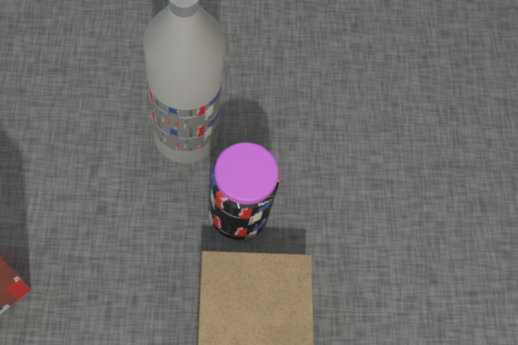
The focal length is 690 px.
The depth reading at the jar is 78 cm.
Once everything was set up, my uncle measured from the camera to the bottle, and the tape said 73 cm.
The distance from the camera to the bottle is 73 cm.
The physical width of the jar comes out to 8 cm.
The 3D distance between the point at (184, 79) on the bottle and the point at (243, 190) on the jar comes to 14 cm.
